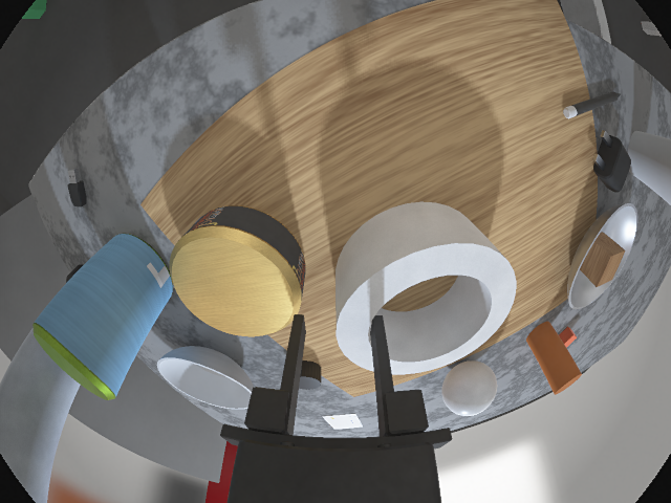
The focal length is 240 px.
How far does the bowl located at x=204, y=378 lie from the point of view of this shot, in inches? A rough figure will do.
Approx. 10 inches

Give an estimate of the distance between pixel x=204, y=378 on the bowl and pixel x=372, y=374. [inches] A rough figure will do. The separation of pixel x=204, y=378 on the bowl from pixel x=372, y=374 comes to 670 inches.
That 670 inches doesn't fit this picture. I'd estimate 8 inches.

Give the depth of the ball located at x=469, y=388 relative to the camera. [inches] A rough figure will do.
Approx. 8 inches

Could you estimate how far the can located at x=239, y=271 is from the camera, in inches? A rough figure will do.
Approx. 5 inches

